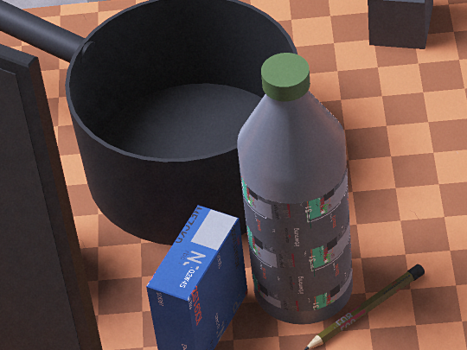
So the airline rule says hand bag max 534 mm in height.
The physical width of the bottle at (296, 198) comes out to 68 mm.
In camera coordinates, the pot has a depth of 1446 mm.
